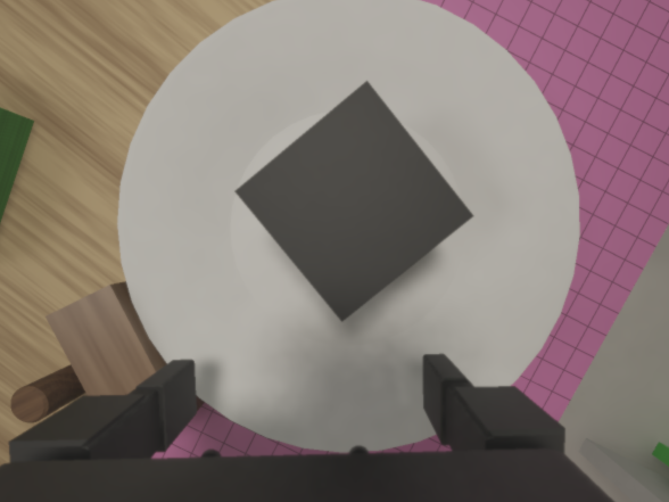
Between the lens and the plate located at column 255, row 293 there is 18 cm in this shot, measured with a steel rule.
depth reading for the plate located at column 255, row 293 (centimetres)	18
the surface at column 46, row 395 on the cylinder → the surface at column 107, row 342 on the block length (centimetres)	3.4
